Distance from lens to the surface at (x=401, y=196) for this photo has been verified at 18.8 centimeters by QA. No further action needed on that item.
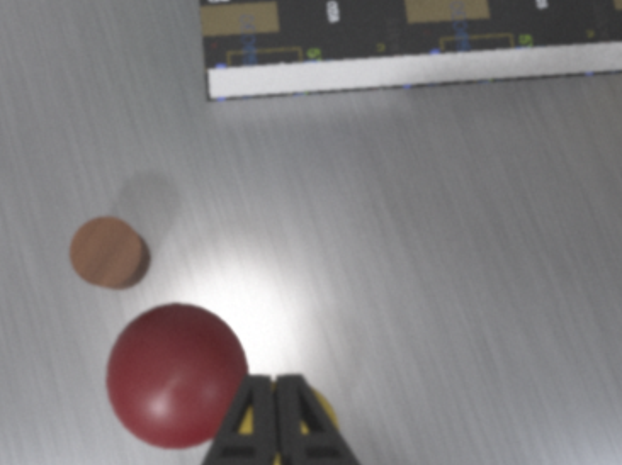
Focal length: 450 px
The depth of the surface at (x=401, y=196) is 18.8 centimeters.
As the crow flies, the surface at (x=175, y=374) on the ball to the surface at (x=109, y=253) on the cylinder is 5.1 centimeters.
